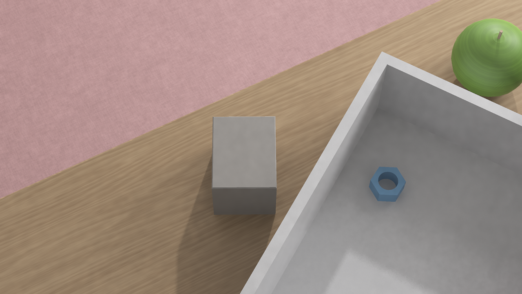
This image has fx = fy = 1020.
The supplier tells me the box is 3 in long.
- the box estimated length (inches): 3
